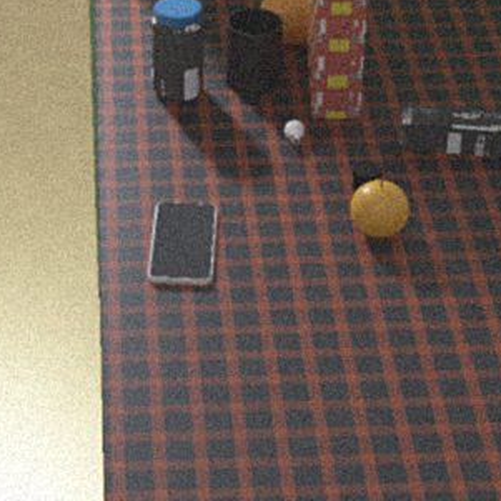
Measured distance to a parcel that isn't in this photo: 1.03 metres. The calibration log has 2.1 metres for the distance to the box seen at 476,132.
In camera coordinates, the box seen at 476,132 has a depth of 2.1 metres.
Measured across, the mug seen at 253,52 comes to 0.07 metres.
